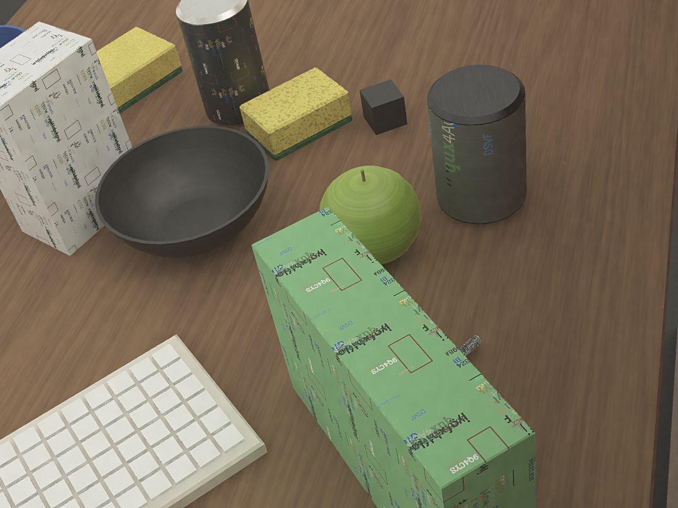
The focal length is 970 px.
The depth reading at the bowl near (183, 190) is 34 inches.
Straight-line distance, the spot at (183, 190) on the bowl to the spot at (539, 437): 16 inches.
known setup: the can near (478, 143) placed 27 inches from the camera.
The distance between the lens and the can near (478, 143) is 27 inches.
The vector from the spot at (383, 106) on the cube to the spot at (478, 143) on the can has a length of 6 inches.
